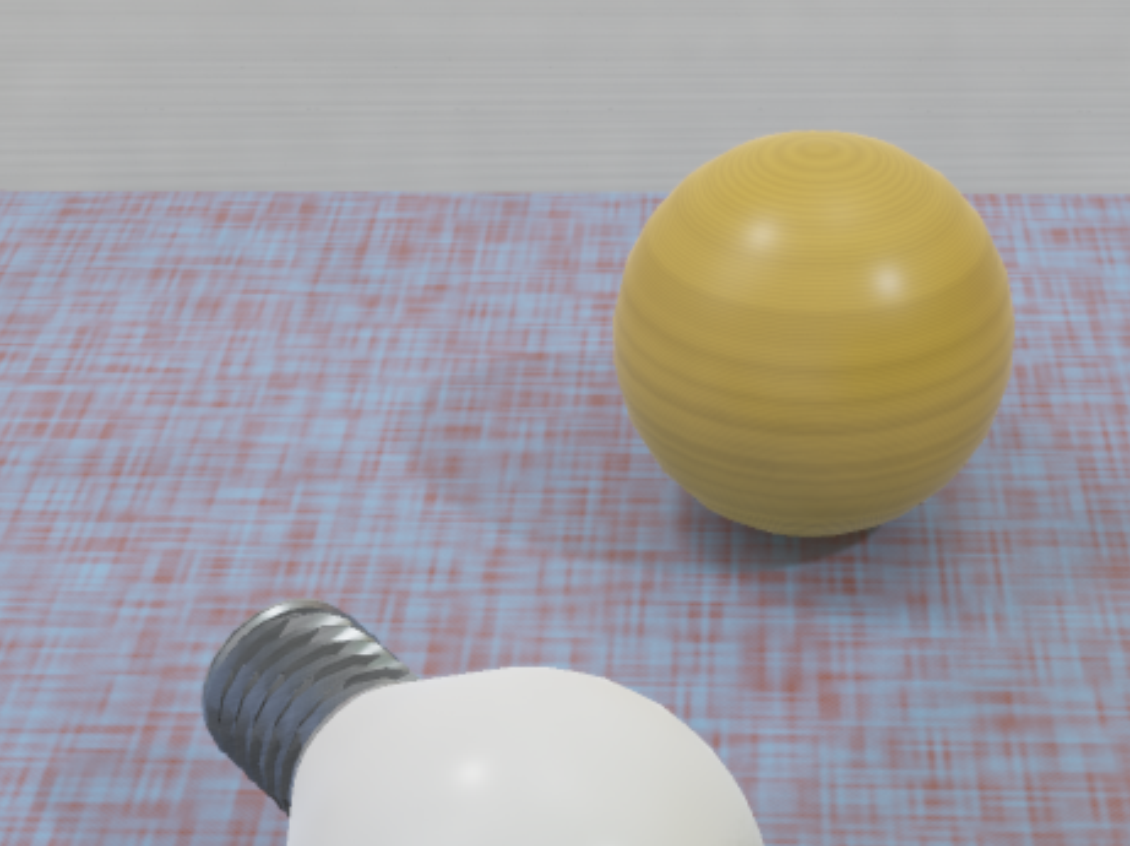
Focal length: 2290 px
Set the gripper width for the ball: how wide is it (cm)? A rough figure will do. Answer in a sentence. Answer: I'd put it at 6 cm.
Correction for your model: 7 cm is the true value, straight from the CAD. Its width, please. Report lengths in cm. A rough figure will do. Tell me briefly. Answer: 7 cm wide.
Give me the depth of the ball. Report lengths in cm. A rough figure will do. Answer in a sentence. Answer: The camera is 38 cm from the ball.
